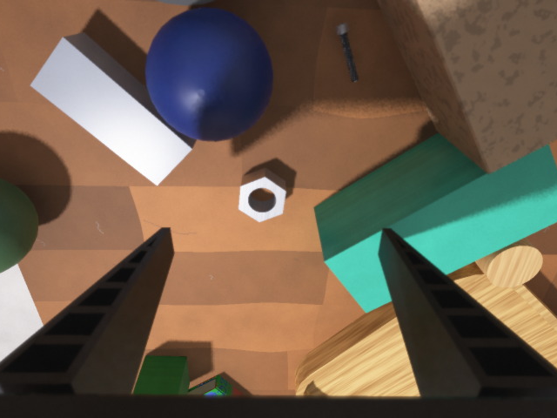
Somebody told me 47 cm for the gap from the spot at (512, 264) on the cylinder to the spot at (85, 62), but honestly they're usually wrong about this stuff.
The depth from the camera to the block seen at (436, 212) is 17 cm.
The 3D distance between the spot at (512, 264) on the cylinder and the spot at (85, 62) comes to 25 cm.
